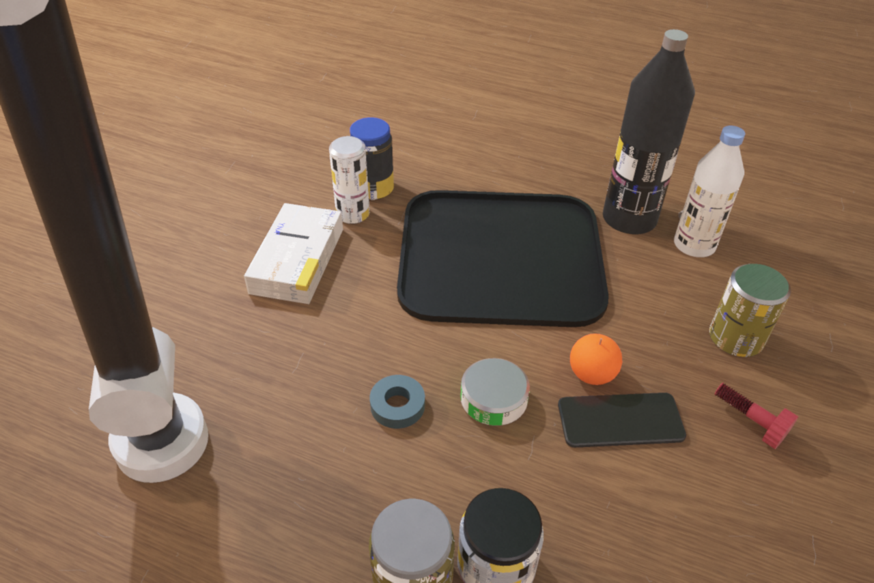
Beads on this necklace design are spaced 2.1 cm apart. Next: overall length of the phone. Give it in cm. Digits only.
14.9

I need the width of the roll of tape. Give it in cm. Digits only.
6.7

